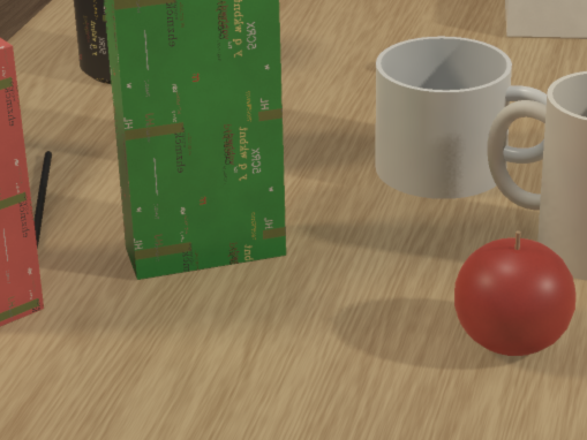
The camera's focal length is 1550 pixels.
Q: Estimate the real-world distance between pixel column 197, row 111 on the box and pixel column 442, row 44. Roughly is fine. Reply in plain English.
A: Roughly 9 inches in a straight line.
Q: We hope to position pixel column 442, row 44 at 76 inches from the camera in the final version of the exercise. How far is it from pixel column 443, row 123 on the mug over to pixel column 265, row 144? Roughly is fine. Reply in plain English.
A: Estimated: 5 inches.
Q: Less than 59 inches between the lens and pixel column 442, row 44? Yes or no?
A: Yes.
